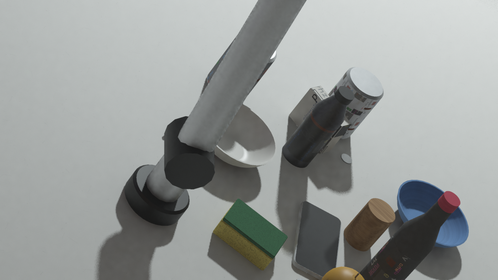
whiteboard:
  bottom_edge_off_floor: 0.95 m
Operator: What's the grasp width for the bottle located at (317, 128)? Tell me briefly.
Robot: The physical width of the bottle located at (317, 128) comes out to 0.05 m.
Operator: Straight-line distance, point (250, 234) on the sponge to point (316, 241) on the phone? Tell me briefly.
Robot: Between point (250, 234) on the sponge and point (316, 241) on the phone, the distance is 0.16 m.
